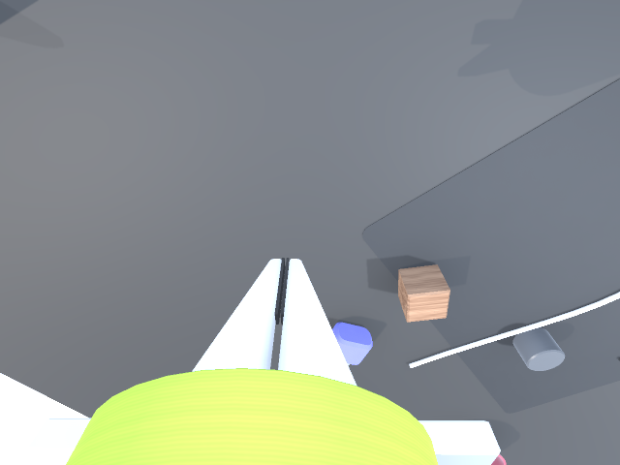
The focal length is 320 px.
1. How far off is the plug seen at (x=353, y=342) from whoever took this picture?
29.5 cm.
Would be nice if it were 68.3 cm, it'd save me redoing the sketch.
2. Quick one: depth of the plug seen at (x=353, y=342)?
29.5 cm.
